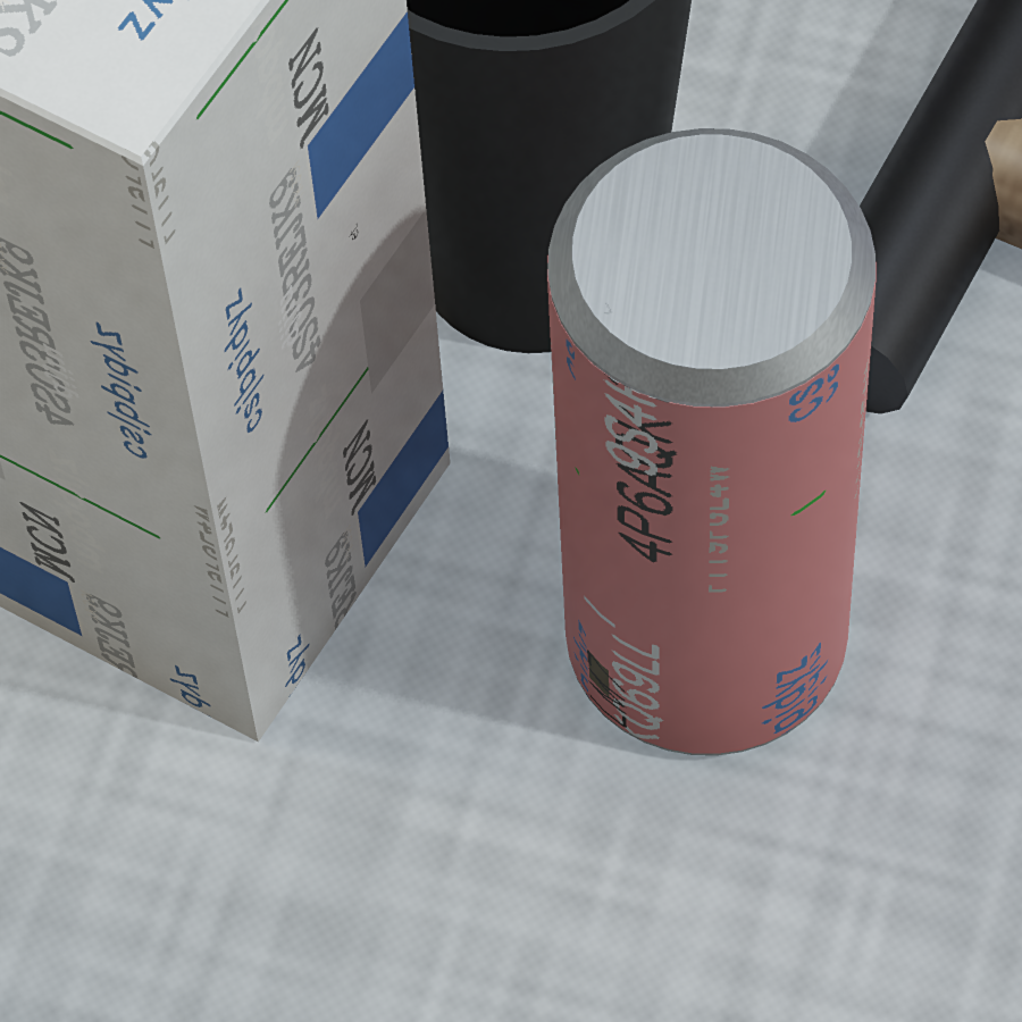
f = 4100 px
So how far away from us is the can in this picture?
The depth is 65.7 centimetres.
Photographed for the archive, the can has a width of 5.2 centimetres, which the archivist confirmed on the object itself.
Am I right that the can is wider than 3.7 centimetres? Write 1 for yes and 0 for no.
1
